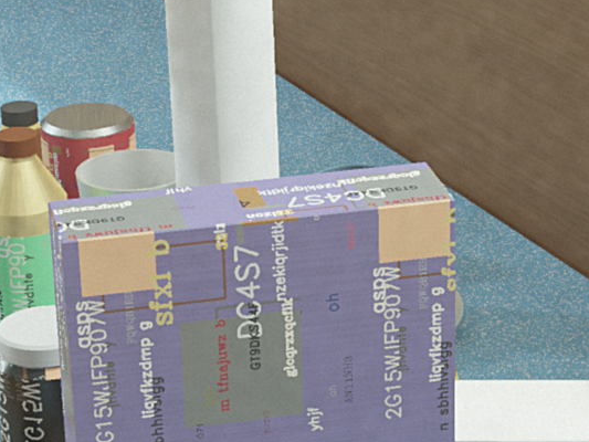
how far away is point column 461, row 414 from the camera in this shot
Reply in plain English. 137.2 centimetres or so.
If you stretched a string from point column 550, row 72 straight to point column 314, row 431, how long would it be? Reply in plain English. Around 70.4 centimetres.
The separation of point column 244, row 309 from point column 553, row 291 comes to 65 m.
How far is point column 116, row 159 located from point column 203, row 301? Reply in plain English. Looks like 61.4 centimetres.
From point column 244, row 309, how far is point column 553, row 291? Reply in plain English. It looks closer to 65.1 centimetres, so I'd double-check that 65 m.
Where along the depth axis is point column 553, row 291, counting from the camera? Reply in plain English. Estimated at 175.2 centimetres.
